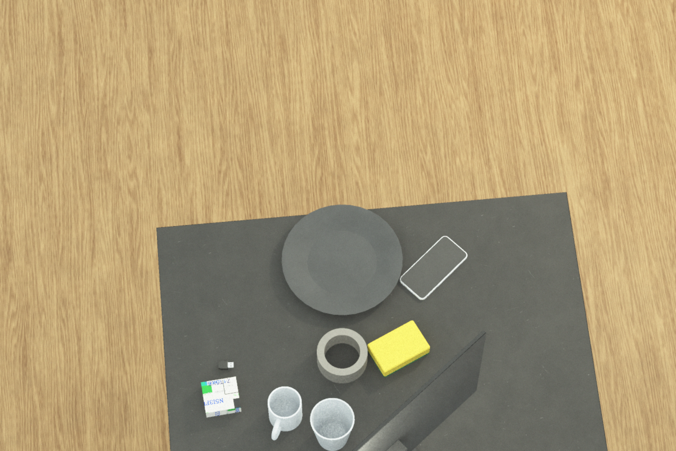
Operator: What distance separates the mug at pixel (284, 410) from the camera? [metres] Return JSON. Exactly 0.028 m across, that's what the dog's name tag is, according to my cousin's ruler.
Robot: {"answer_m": 4.23}
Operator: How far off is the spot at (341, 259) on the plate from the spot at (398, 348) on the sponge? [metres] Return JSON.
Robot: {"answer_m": 0.25}
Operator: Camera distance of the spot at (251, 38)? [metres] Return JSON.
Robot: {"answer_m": 5.5}
